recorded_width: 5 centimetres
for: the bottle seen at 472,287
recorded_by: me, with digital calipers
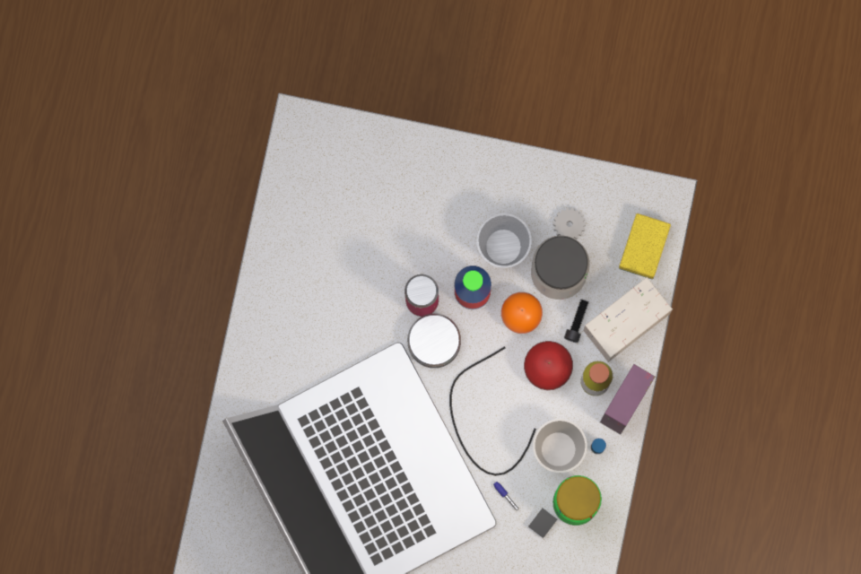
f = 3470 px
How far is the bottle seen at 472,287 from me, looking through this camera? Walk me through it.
Actual size = 5.0 cm (from the question)
Opposite edges: (454, 287), (491, 287)
Size in pixels = 491 − 454 = 37 px
Depth = focal length × actual size / size in pixels = 3470 × 5.0 / 37 = 468.9 cm
